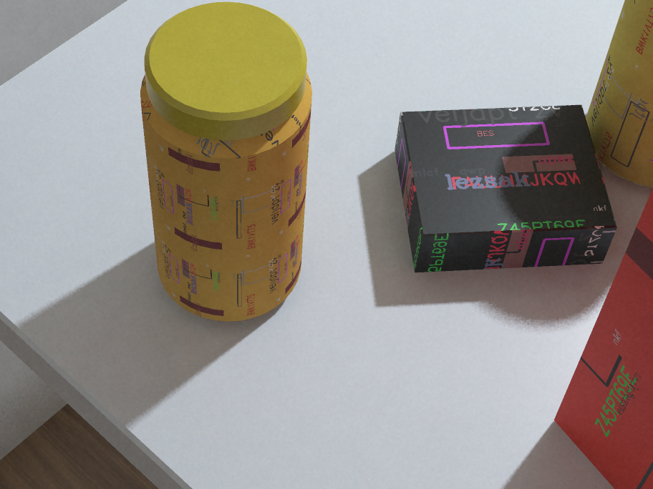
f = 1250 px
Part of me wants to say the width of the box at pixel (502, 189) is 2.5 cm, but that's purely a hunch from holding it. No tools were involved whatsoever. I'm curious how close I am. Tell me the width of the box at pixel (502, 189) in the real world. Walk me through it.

Depth ≈ 58.0 cm
Edge pixels: (401, 192), (604, 182)
Size in the image = √((604 − 401)² + (192 − 182)²) = 203 px
Physical size = depth × size in the image ÷ focal length = 58.0 × 203 ÷ 1250 = 9.4 cm
